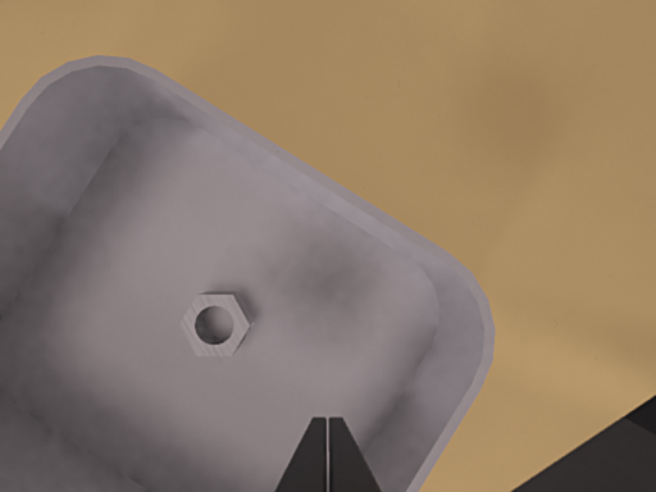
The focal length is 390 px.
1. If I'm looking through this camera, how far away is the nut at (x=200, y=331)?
I'd say 211 mm.
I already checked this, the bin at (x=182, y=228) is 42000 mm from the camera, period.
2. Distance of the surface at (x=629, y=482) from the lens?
Depth: 1051 mm.
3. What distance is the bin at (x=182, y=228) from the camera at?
Roughly 222 mm. The 42000 mm figure must have the wrong number or unit.
